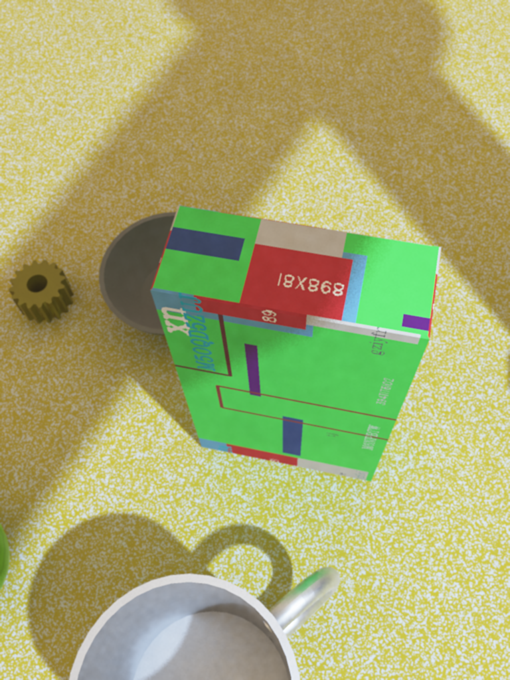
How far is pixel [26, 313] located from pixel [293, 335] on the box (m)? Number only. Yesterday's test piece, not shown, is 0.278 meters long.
0.246
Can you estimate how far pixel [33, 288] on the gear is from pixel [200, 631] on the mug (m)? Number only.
0.234
